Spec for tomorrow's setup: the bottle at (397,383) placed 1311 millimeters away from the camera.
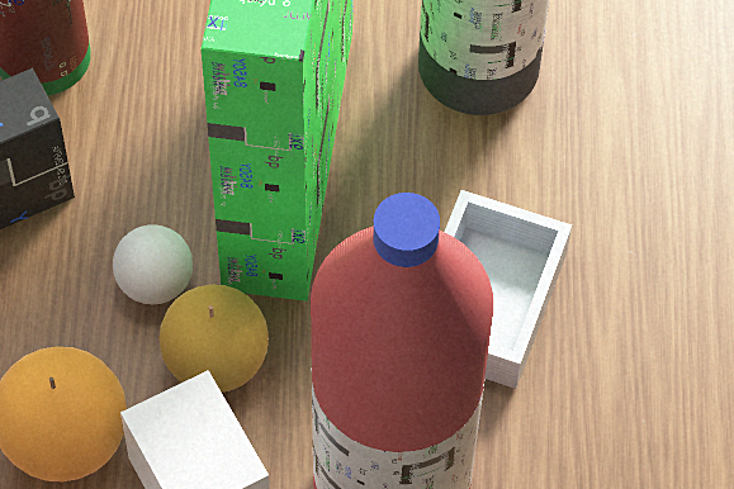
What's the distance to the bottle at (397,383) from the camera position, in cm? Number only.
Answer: 111.9
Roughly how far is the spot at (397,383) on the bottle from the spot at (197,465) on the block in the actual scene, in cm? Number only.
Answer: 20.2
